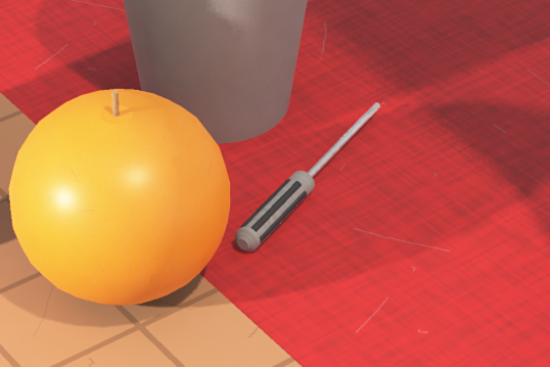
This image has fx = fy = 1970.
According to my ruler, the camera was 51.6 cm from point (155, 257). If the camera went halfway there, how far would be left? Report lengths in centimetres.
25.8 cm.
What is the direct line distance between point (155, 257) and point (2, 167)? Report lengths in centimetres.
9.7 cm.
